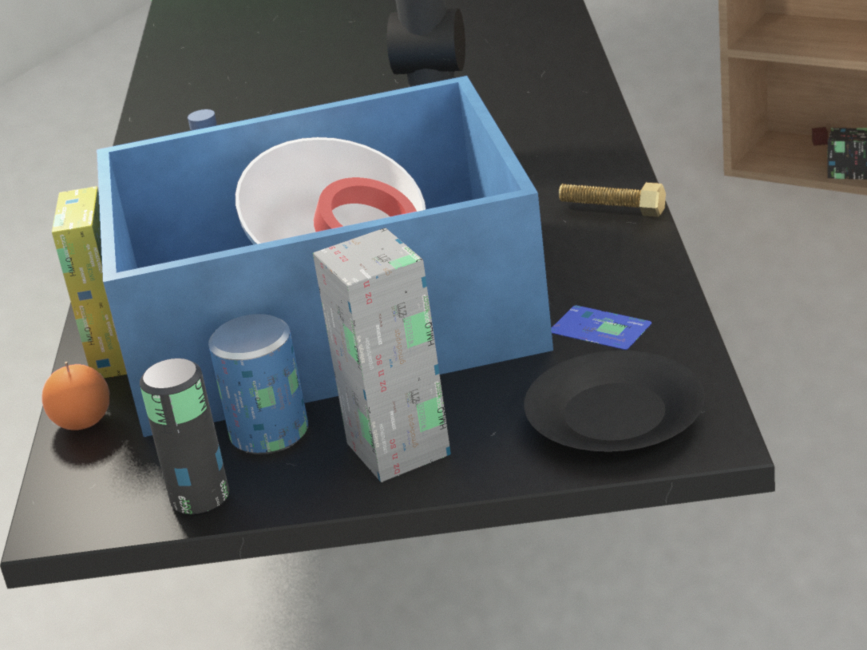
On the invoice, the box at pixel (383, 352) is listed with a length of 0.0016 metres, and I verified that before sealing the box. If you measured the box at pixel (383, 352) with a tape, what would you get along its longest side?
That 0.0016 metres doesn't fit this picture. I'd estimate 0.21 metres.

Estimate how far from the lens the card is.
Roughly 1.58 metres.

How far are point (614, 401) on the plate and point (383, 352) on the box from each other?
~0.24 metres

